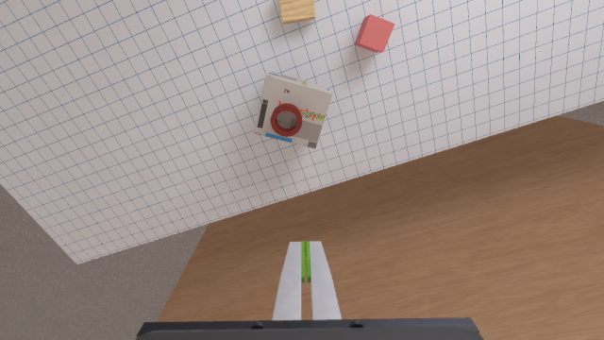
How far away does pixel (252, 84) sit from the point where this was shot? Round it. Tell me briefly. Looks like 18 in.
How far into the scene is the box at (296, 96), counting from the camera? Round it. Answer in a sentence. That's 15 in.
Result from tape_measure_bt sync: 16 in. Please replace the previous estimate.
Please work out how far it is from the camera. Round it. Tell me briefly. 16 in, as you mentioned.
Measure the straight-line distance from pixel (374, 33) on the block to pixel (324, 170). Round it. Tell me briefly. Straight line: 11 in.
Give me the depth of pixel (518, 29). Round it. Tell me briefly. 18 in from the camera.
